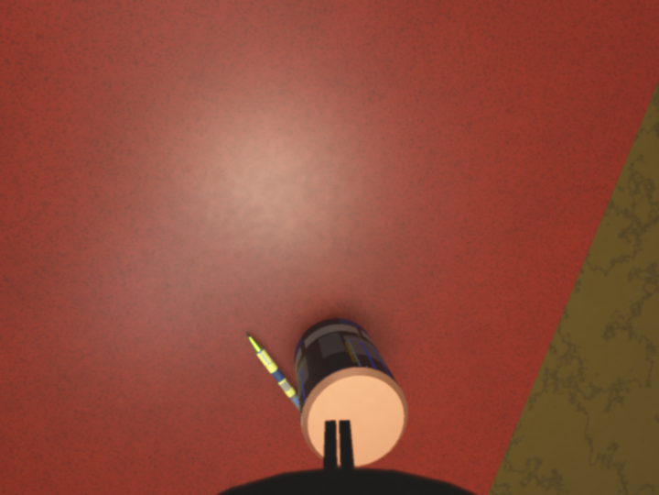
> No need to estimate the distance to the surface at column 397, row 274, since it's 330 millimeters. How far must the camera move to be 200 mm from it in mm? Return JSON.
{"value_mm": 130}
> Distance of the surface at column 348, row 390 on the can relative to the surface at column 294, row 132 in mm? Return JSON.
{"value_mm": 177}
